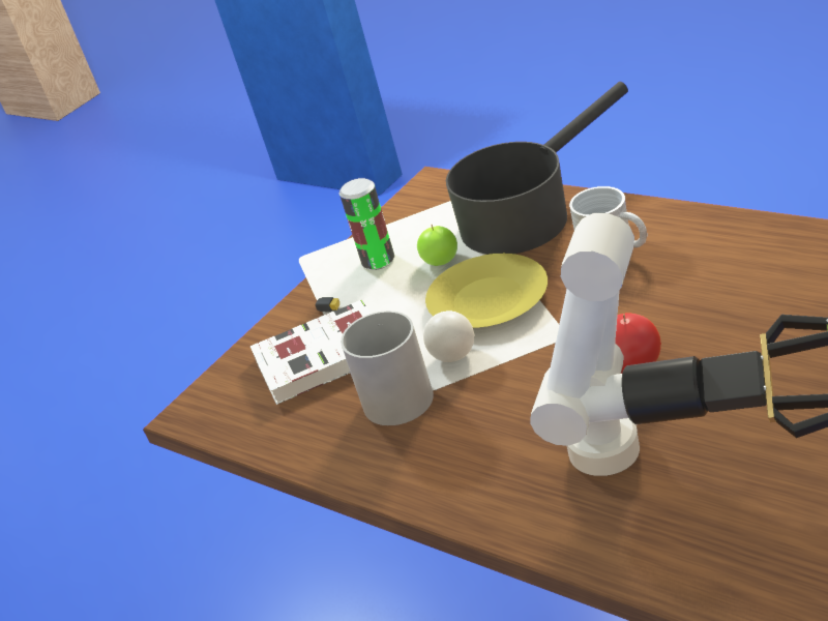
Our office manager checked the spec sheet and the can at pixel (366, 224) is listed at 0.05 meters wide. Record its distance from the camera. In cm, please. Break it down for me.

Real span ≈ 5.0 cm (your figure)
Edges: (350, 229), (383, 219)
Span in pixels = sqrt((383 - 350)^2 + (229 - 219)^2) = 34 px
Focal length ≈ 1130 px
Depth = focal length * real span / span in pixels = 1130 * 5.0 / 34 = 166.2 cm
